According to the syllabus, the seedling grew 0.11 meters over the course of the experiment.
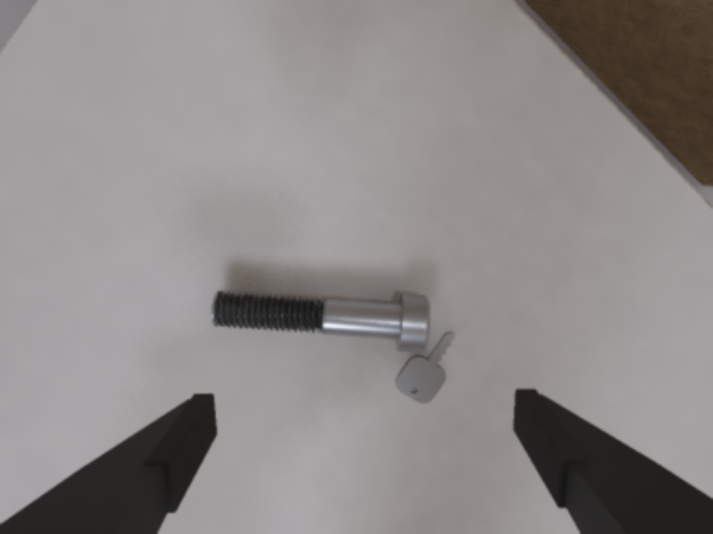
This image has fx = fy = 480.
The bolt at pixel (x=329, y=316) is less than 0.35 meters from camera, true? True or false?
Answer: true
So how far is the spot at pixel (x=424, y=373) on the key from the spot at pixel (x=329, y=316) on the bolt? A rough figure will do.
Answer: 0.07 meters
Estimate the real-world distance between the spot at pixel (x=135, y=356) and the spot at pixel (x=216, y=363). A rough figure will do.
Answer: 0.05 meters
